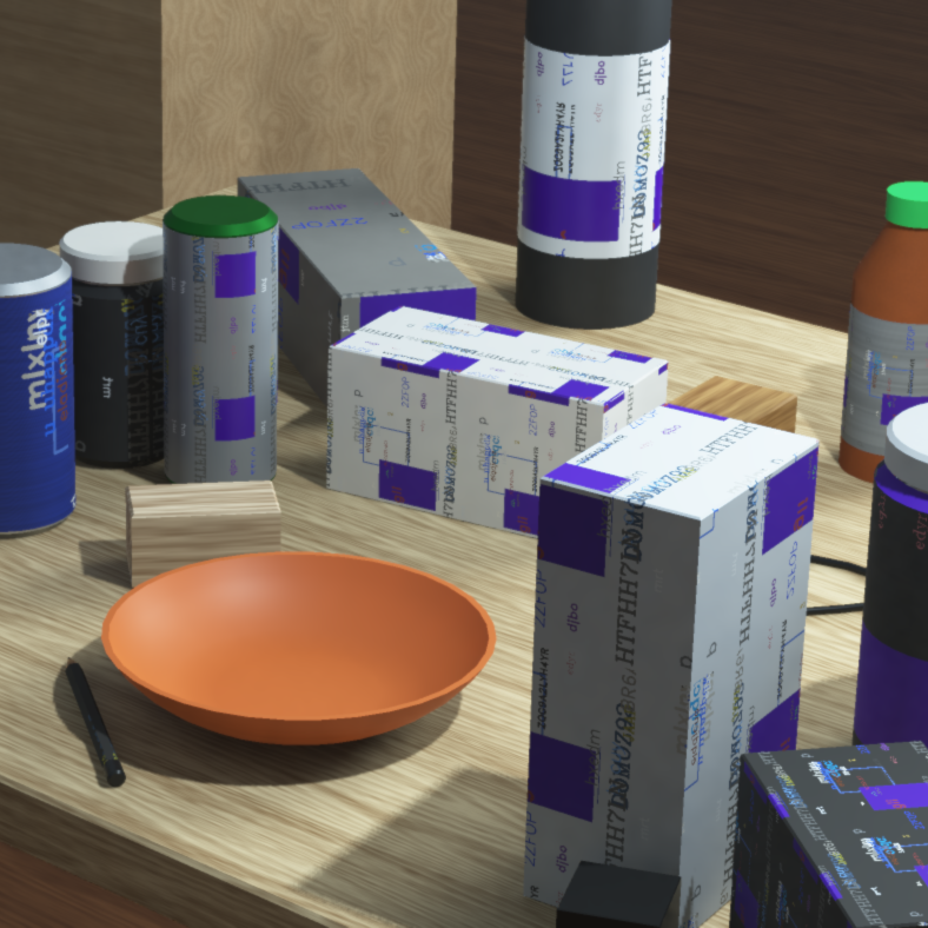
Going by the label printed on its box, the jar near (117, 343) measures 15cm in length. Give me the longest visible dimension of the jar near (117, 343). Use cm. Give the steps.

Actual size = 15.0 cm (as stated)
No estimate is needed, so the answer is 15.0 cm.
